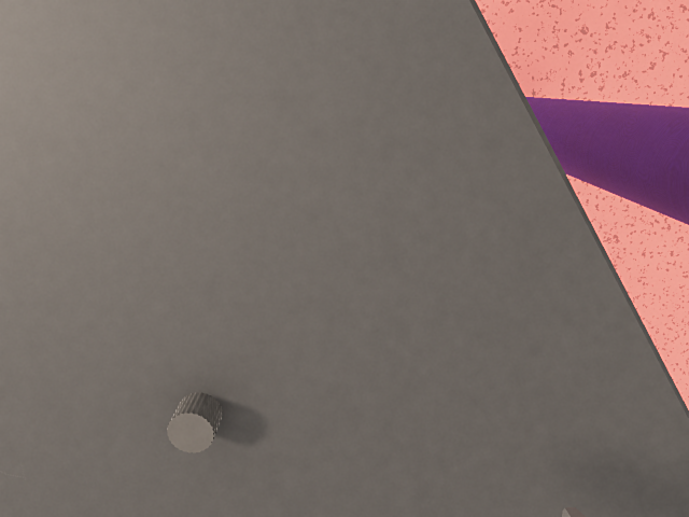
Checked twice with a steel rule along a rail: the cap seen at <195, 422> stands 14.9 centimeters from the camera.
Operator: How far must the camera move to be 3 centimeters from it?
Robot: 11.9 centimeters
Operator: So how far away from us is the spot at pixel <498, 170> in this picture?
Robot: 13.7 centimeters
